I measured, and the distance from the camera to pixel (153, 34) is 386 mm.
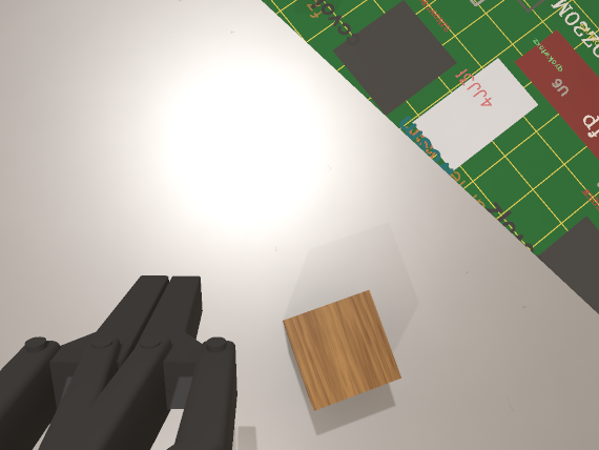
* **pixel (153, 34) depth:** 386 mm
